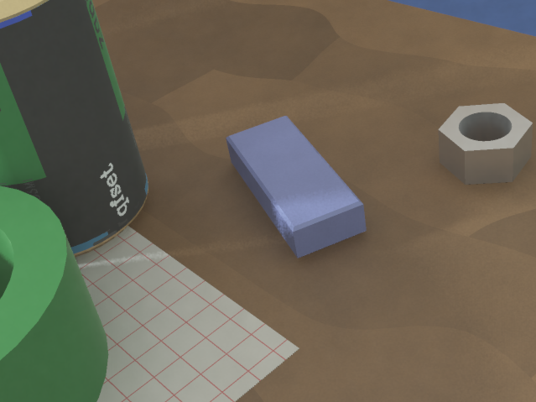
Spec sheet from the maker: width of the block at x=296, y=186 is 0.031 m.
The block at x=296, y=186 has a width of 0.031 m.
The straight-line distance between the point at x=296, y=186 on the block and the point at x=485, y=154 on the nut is 0.075 m.
